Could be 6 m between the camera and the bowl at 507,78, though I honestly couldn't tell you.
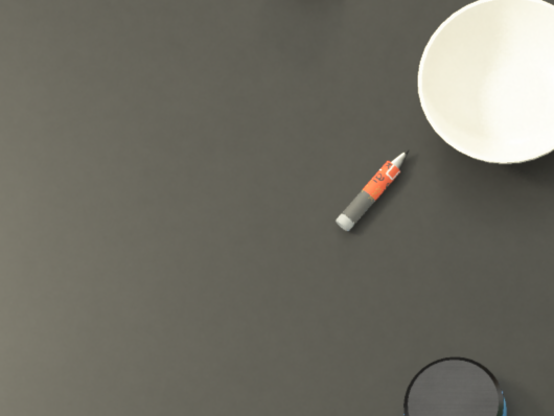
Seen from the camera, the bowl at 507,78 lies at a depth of 3.3 m.
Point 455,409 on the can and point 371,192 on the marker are 0.2 m apart.
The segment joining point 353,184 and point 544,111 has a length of 0.2 m.
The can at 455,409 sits 3.2 m from the camera.
